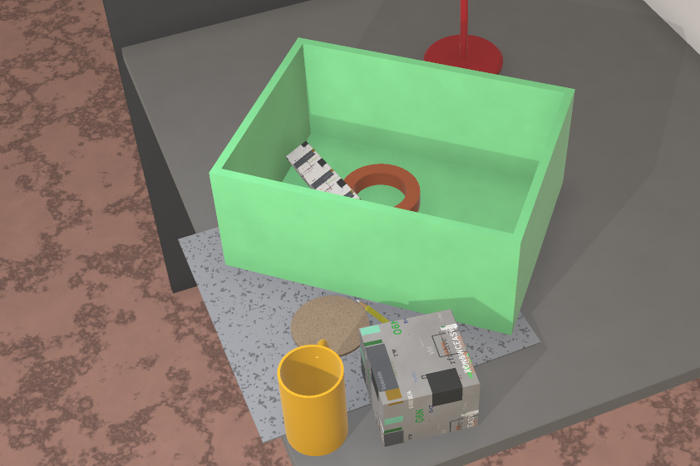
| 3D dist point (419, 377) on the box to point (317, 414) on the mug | 0.4 feet |
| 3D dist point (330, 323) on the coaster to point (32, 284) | 3.7 feet |
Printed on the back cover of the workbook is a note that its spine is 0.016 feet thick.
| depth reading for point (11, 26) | 9.9 feet |
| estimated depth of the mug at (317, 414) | 4 feet |
